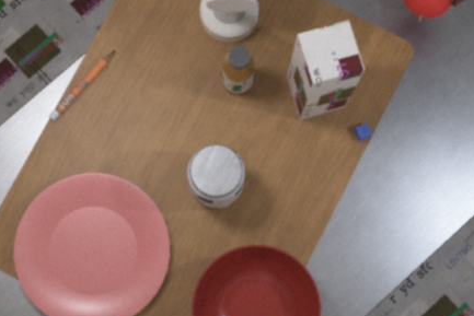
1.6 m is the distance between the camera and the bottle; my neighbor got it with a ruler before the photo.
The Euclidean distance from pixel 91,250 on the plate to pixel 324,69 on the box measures 0.5 m.
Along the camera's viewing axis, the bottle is 1.6 m out.
